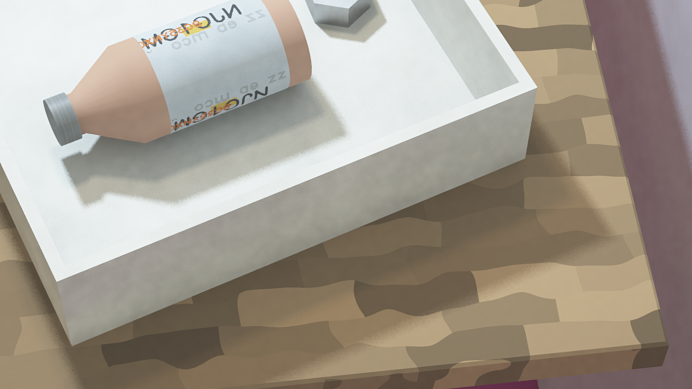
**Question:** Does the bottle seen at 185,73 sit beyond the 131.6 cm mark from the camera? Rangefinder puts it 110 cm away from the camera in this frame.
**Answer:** No.

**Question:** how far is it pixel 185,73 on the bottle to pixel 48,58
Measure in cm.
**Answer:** 12

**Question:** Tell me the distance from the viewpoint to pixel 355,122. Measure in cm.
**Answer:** 115.2

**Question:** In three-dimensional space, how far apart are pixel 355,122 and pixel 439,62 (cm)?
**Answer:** 7.1

